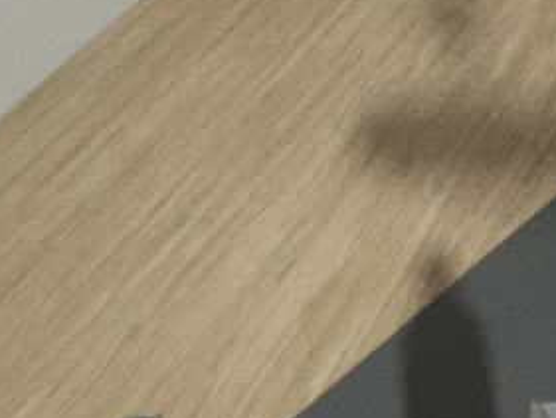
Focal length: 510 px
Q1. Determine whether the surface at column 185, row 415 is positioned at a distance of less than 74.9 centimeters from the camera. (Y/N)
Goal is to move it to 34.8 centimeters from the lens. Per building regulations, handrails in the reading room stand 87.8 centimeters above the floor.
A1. Y

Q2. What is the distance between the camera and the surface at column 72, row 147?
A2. Approximately 72.4 centimeters.

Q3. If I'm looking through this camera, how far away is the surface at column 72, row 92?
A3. Roughly 79.2 centimeters.

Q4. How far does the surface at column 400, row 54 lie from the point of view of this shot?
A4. 60.2 centimeters from the camera.

